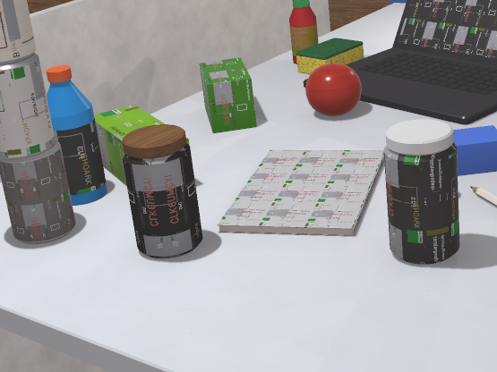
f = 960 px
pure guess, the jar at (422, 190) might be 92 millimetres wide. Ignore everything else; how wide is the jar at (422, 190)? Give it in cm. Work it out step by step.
Distance from the camera ≈ 96.9 cm
Opposite edges: (387, 193), (457, 189)
Apparent span = sqrt((457 - 387)^2 + (193 - 189)^2) = 70 px
Physical span = distance from the camera * apparent span / focal length = 96.9 * 70 / 960 = 7.1 cm
